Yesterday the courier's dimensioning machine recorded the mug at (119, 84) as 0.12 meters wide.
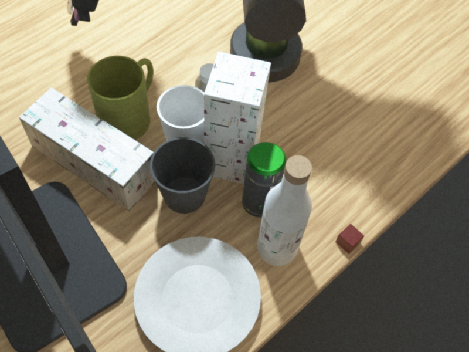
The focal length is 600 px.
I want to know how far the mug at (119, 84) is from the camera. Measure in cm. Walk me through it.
Real size ≈ 12.0 cm, as given
Edge pixels: (91, 95), (147, 99)
Size in pixels = sqrt((147 - 91)^2 + (99 - 95)^2) = 56 px
Depth = focal length * real size / size in pixels = 600 * 12.0 / 56 = 128.6 cm
